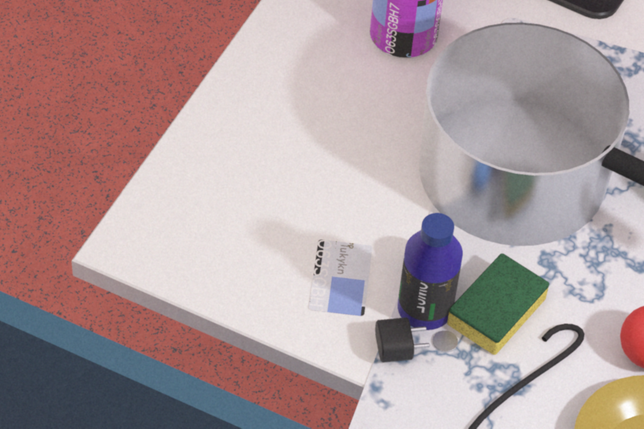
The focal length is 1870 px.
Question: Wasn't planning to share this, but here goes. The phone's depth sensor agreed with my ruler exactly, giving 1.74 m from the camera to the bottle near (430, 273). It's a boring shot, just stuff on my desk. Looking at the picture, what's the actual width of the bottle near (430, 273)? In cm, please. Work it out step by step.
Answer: Depth = 174.0 cm, as given
Opposite edges: (402, 266), (459, 275)
Size in the image = sqrt((459 - 402)^2 + (275 - 266)^2) = 58 px
Actual size = depth * size in the image / focal length = 174.0 * 58 / 1870 = 5.4 cm
